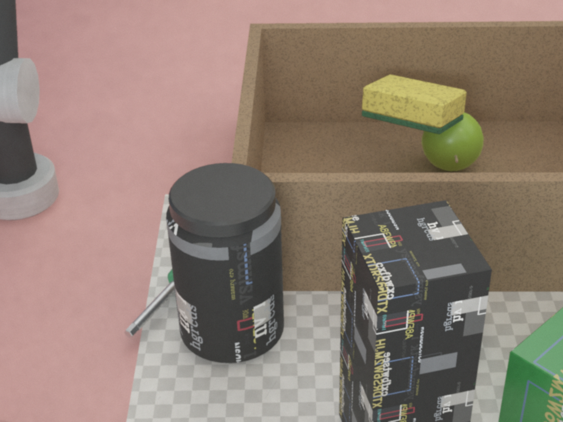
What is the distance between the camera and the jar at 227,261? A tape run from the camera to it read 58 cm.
58 cm.
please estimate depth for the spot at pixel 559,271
~67.7 cm.
